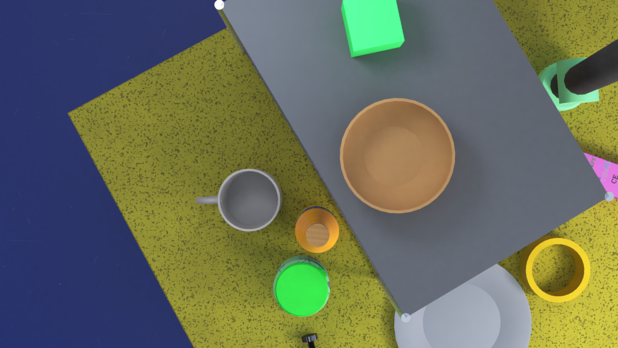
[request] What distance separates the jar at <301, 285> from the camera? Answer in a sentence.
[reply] The range from the camera to the jar at <301, 285> is 1377 mm.
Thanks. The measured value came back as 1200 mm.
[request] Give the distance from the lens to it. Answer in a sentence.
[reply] The range from the camera to the jar at <301, 285> is 1200 mm.
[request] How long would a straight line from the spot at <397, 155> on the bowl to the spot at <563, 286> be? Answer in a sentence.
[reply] The distance from the spot at <397, 155> on the bowl to the spot at <563, 286> is 469 mm.
